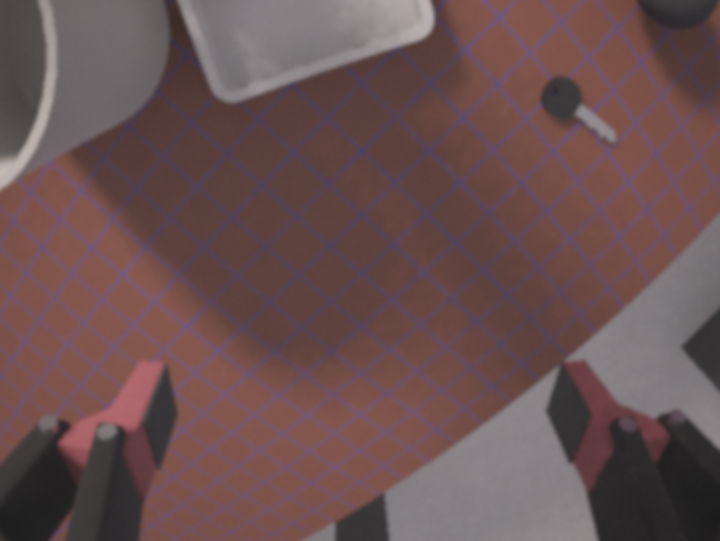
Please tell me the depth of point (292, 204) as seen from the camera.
9 inches
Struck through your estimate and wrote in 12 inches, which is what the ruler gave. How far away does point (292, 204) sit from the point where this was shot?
12 inches
